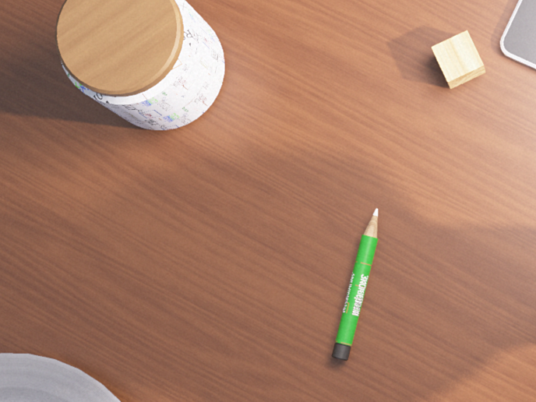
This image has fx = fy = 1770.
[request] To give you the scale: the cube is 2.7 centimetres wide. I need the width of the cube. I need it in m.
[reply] 0.027 m
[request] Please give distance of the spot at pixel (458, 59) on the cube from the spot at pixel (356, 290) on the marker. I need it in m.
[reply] 0.174 m
